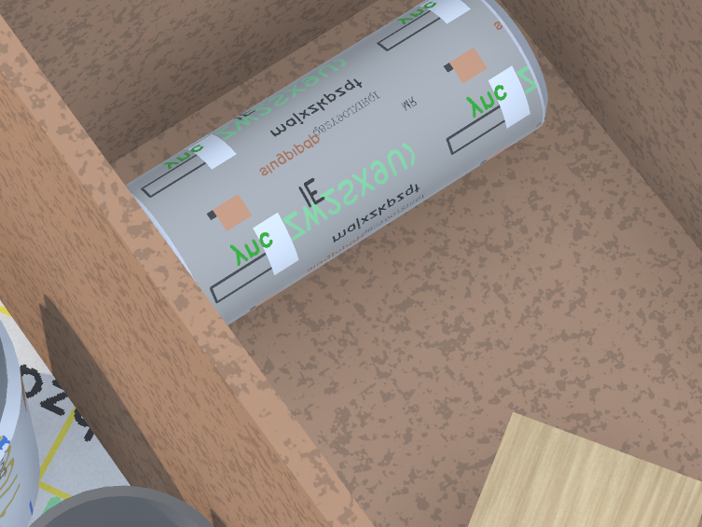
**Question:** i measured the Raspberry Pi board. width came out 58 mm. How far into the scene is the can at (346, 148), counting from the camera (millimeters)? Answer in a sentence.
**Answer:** I'd say 943 mm.

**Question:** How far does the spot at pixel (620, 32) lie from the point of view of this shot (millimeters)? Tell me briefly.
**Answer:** Around 944 mm.

